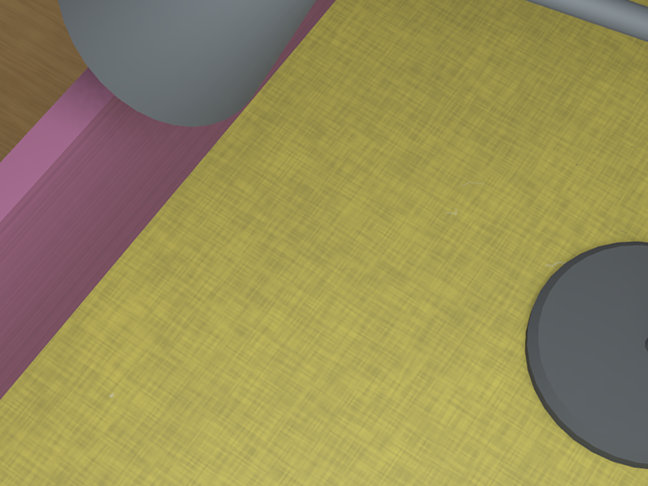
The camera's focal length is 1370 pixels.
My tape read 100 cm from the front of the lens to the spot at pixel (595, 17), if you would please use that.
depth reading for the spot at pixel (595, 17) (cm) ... 100
